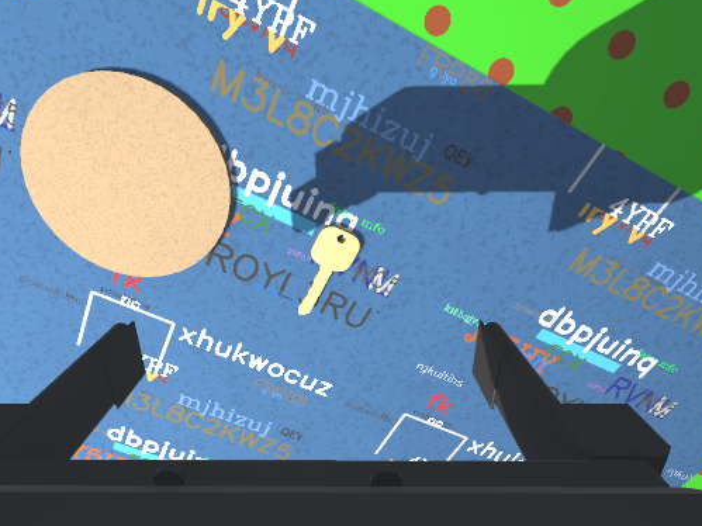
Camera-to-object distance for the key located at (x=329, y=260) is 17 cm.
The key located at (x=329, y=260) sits 17 cm from the camera.
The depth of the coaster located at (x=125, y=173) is 15 cm.
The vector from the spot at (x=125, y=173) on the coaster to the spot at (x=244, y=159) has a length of 5 cm.
